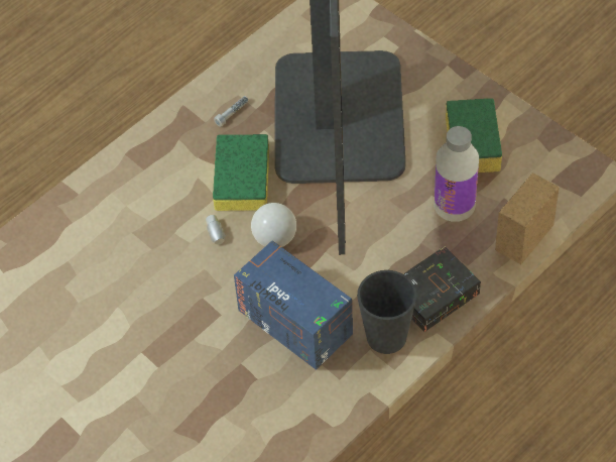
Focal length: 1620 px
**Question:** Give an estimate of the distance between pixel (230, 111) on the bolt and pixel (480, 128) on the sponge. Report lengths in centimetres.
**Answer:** roughly 33 cm

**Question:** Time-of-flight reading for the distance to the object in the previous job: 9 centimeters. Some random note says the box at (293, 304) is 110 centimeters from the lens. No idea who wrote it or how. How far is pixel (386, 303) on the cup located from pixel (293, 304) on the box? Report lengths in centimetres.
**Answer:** roughly 12 cm

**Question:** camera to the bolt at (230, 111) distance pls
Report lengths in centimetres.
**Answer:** roughly 215 cm

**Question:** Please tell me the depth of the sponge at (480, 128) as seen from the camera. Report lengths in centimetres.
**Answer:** roughly 209 cm

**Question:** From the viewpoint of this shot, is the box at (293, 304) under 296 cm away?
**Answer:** yes

